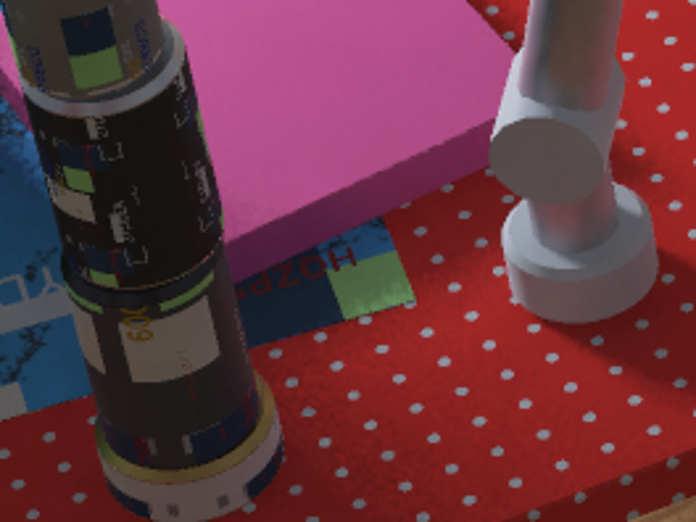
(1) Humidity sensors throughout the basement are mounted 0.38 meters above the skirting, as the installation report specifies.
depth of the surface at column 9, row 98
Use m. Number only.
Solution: 2.73
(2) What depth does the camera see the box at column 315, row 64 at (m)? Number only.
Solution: 2.68
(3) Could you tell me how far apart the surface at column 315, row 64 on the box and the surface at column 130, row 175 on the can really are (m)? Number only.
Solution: 0.35
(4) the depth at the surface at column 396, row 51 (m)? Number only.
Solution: 2.68
